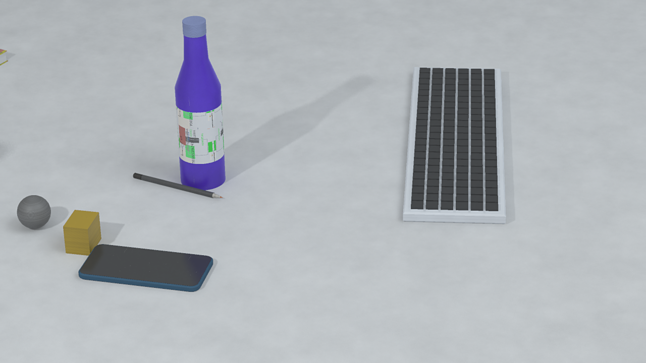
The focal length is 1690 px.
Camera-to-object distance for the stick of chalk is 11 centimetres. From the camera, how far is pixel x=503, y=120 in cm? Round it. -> 240 centimetres
